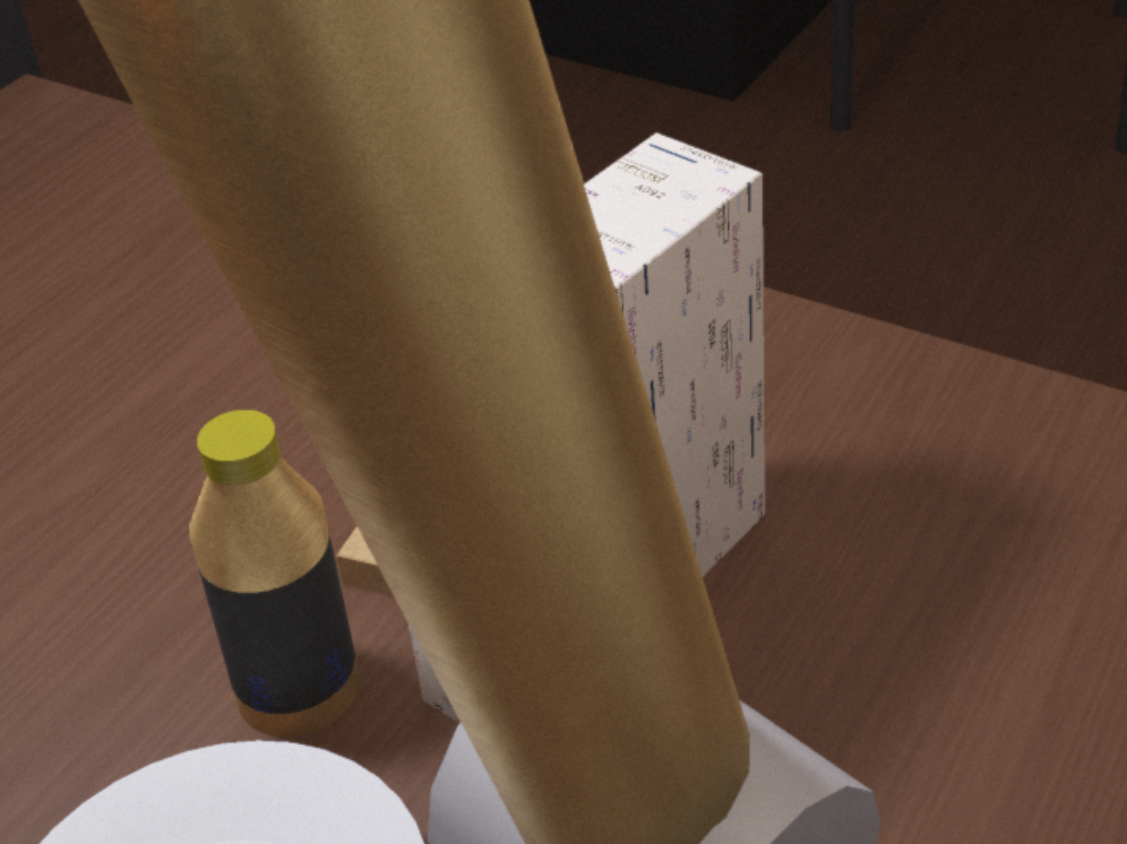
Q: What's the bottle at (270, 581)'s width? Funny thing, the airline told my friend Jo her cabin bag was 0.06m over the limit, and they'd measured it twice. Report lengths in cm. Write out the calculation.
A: Distance ≈ 71.4 cm
Endpoints: (204, 588), (333, 556)
Size in the image = √((333 − 204)² + (588 − 556)²) = 133 px
Focal length ≈ 1750 px
Actual size = distance × size in the image ÷ focal length = 71.4 × 133 ÷ 1750 = 5.4 cm
